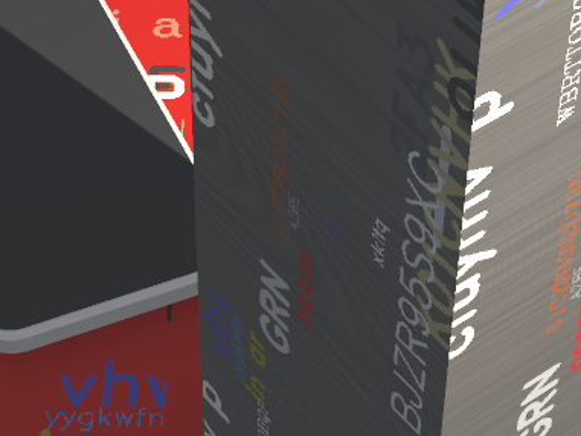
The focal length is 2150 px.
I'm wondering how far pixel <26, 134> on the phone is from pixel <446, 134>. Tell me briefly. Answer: roughly 25.6 cm
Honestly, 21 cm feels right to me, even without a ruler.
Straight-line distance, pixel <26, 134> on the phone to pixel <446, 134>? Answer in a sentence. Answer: That's roughly 25.6 cm.
